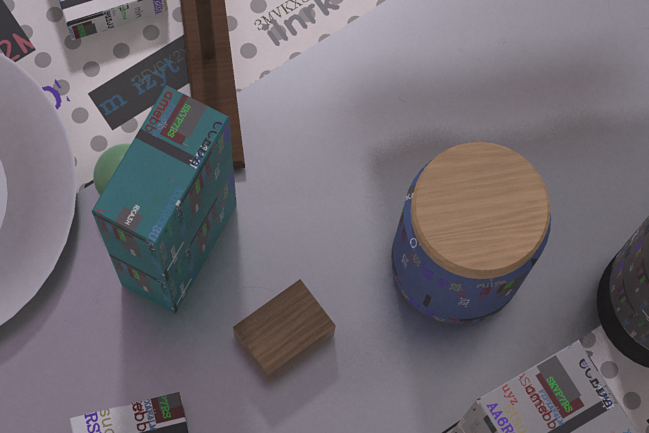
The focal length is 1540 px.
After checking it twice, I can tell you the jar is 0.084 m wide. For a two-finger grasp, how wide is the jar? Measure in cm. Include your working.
True size = 8.4 cm (from the question)
So the width is 8.4 cm.
